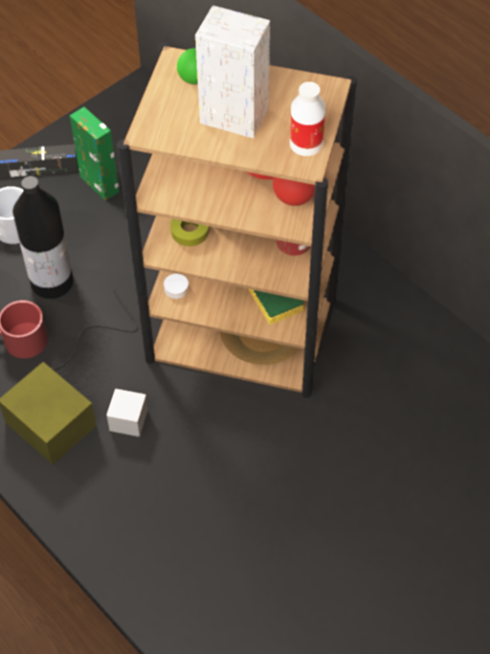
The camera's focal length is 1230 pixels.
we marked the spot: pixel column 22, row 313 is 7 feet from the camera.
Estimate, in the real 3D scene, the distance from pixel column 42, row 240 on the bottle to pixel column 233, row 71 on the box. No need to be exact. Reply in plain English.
2 feet

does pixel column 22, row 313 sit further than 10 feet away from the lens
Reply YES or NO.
NO

